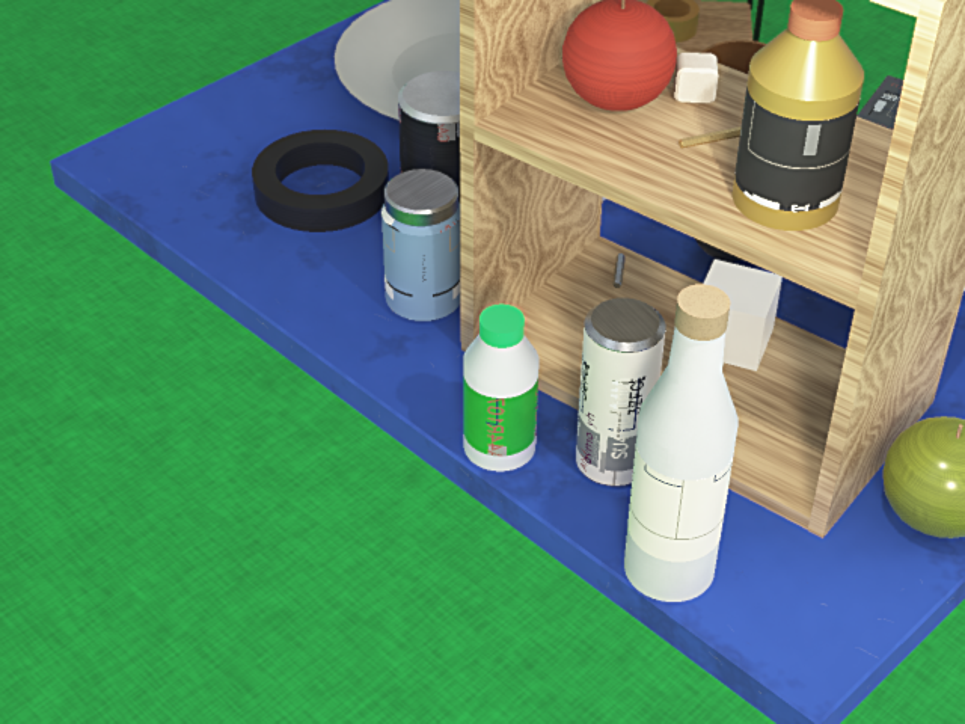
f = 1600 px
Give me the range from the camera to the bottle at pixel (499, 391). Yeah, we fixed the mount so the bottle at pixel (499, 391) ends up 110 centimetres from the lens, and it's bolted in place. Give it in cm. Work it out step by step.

Distance = 110.0 cm, as given
There's nothing to calculate: the depth is 110.0 cm.
